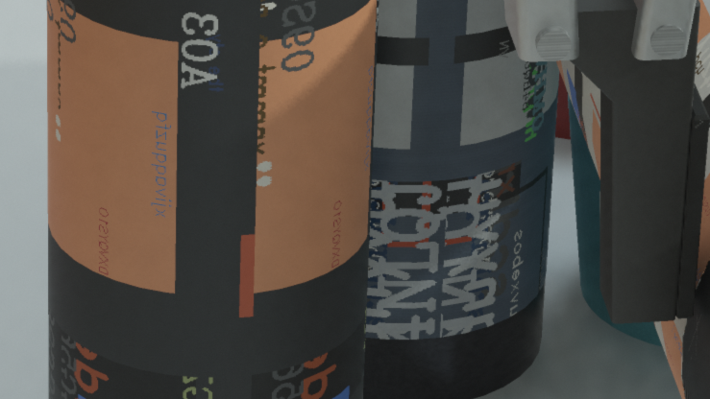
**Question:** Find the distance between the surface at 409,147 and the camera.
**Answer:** 694 mm.

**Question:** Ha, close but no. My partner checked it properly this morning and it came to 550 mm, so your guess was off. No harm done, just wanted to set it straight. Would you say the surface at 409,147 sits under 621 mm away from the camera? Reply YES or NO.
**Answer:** YES.

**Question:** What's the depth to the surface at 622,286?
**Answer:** 417 mm.

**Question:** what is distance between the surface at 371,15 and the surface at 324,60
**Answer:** 11 mm.

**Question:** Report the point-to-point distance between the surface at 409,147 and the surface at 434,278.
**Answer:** 22 mm.

